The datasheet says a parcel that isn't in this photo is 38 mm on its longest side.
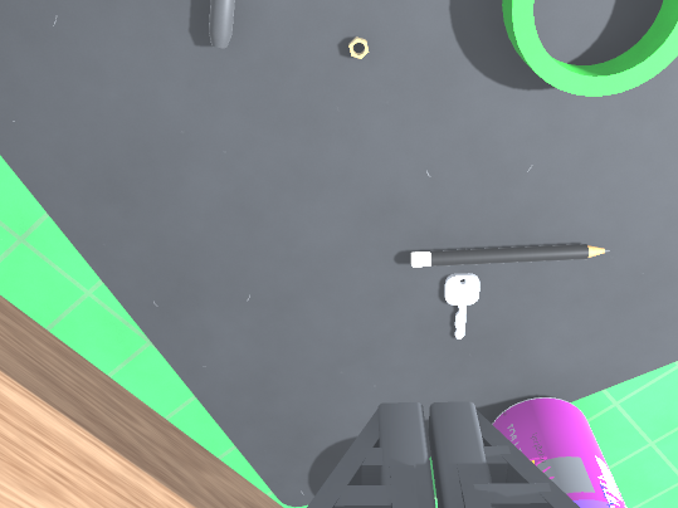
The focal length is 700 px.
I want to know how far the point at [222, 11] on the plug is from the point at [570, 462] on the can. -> 334 mm
